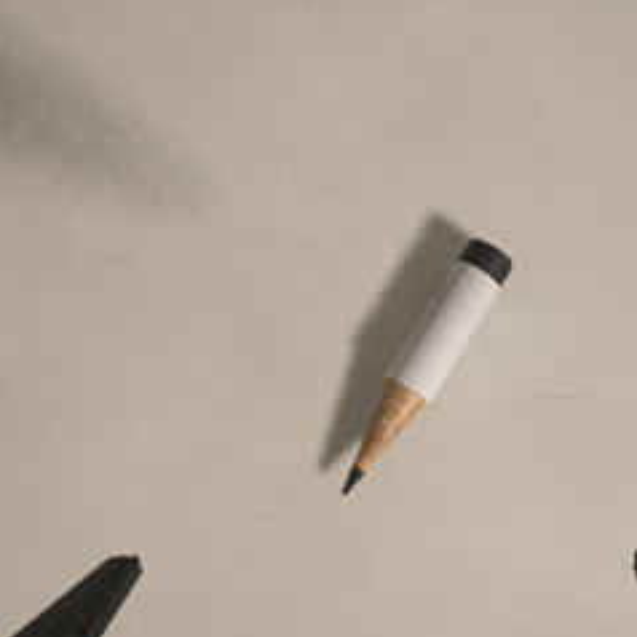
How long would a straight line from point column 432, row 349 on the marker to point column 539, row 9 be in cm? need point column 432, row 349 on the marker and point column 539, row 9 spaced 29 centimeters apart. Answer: 13.3 centimeters
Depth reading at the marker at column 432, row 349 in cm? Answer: 25 centimeters
